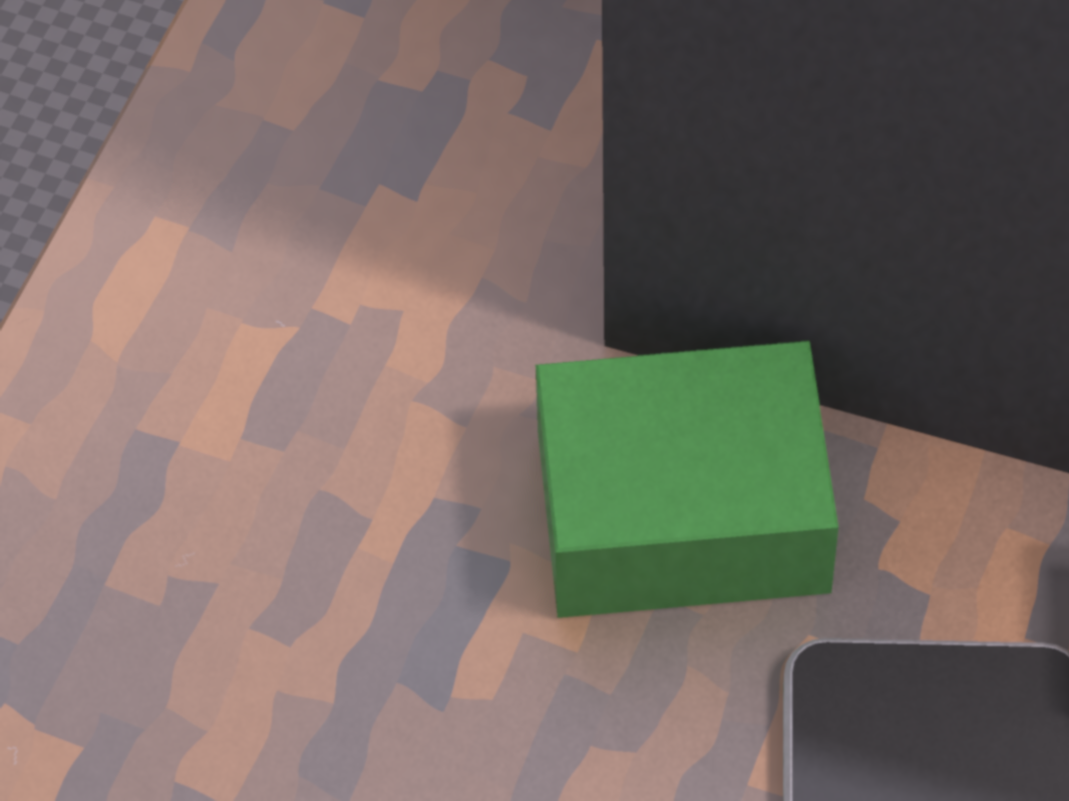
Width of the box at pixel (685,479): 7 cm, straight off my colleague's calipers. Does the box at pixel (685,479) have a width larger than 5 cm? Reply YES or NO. YES
